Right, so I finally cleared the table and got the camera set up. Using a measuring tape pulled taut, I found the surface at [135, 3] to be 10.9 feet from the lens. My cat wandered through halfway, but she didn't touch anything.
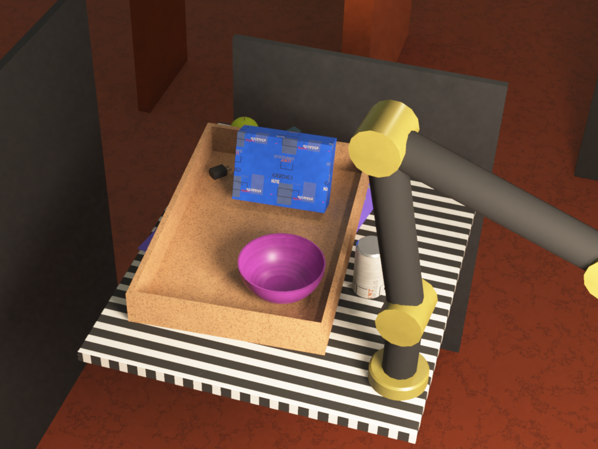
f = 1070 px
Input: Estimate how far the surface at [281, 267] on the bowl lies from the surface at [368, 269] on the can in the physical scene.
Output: 0.6 feet
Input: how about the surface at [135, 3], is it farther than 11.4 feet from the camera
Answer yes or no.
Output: no
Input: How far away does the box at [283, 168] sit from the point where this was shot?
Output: 6.9 feet
